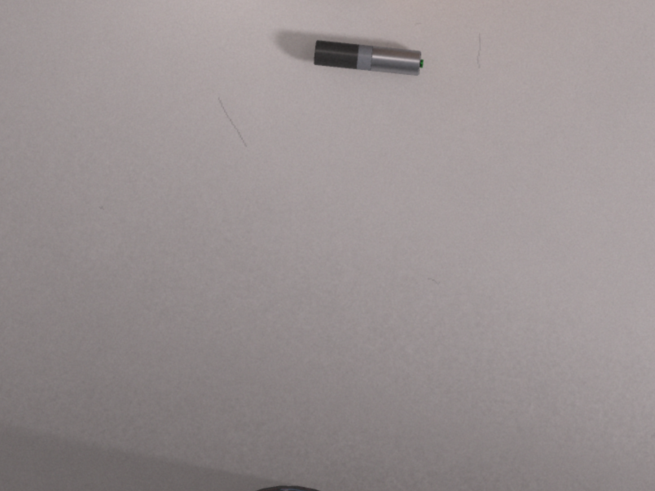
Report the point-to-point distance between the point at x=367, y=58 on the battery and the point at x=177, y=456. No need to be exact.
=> ~0.2 metres.
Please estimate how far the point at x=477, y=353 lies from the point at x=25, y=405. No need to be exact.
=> ~0.2 metres.
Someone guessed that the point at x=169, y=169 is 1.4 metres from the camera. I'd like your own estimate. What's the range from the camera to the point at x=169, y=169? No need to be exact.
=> ~1.3 metres.
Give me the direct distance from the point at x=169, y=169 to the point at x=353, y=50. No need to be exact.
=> ~0.1 metres.
